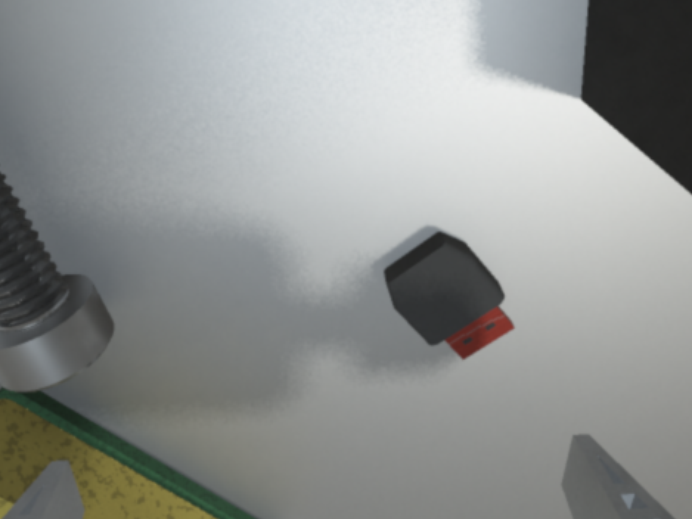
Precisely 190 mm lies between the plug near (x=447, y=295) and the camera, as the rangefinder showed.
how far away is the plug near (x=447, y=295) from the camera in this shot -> 190 mm
